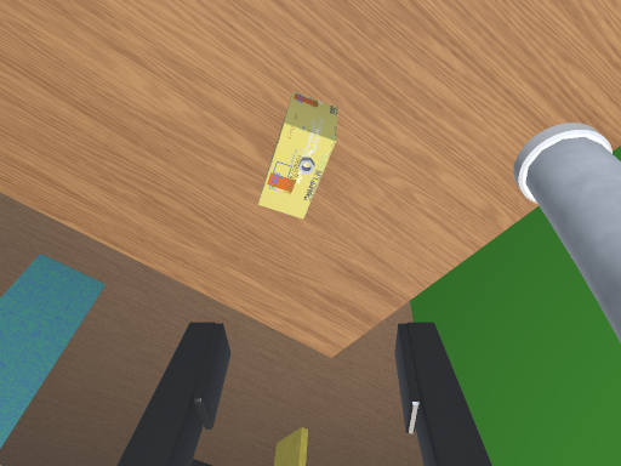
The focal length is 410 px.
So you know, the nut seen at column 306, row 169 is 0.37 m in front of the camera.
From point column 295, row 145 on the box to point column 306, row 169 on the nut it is 0.024 m.
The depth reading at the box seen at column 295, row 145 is 0.359 m.
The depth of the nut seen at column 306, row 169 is 0.37 m.
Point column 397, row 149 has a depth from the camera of 0.442 m.
